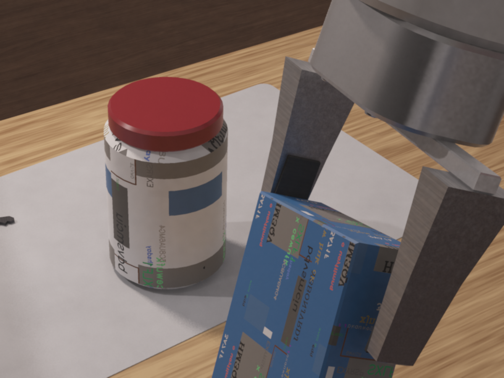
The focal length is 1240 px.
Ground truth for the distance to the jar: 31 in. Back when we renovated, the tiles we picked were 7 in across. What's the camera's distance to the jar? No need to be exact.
31 in
